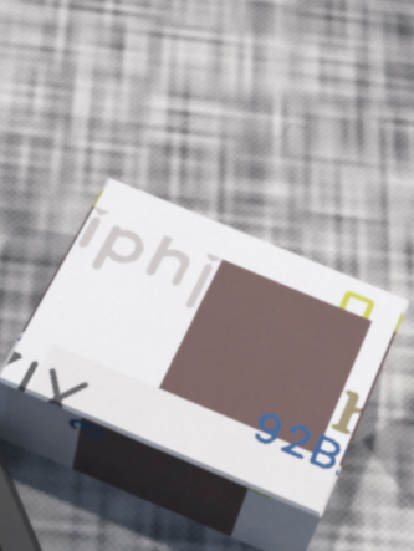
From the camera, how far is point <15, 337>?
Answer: approximately 17.5 inches
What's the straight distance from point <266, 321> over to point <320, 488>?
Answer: approximately 1.8 inches
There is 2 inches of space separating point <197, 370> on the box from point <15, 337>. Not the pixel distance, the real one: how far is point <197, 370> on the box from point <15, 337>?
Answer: 2 inches
